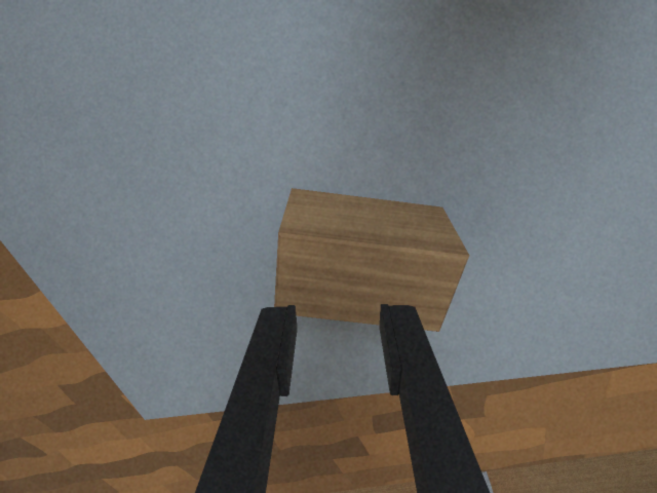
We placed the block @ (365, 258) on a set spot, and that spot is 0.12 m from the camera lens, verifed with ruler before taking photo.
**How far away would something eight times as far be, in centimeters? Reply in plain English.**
That would be 96 cm.

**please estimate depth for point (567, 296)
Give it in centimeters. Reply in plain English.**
The depth is 17.5 cm.

